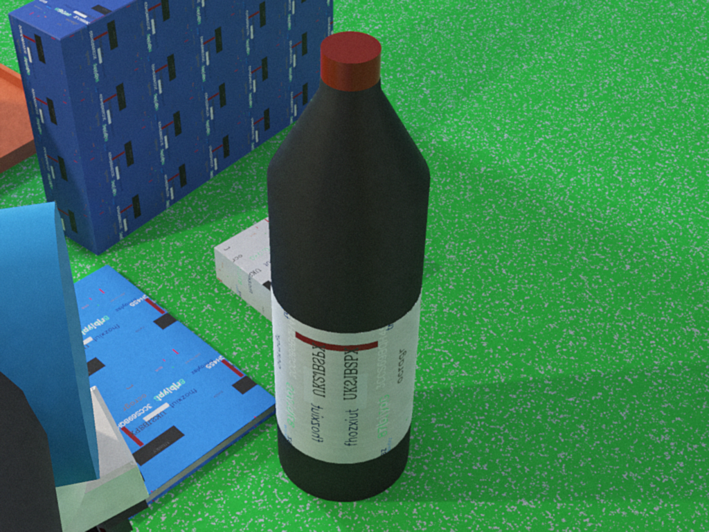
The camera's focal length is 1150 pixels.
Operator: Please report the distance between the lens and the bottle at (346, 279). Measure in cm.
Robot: About 61.1 centimetres
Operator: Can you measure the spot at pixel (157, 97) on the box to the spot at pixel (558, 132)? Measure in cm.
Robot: About 37.5 centimetres
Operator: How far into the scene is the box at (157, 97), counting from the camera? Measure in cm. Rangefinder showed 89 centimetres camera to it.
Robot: 89 centimetres
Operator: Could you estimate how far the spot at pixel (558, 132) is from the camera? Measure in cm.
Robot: About 105.3 centimetres
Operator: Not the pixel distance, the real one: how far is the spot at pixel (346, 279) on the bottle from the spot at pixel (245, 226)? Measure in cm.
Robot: About 34.7 centimetres
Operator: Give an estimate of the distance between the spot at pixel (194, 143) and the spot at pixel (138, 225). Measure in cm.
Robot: About 8.2 centimetres
